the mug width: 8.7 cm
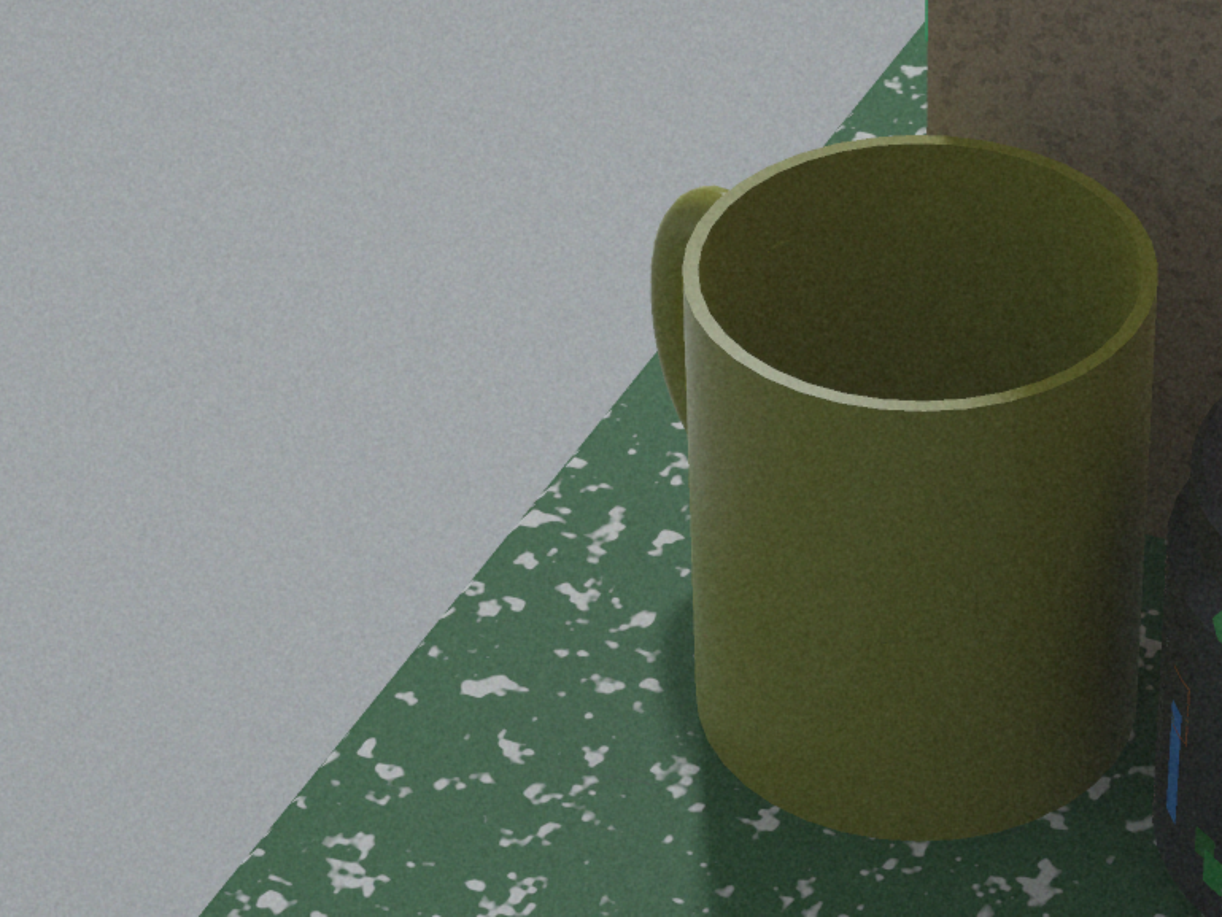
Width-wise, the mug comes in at 8.7 cm.
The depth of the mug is 78.8 cm.
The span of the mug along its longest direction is 13.8 cm.
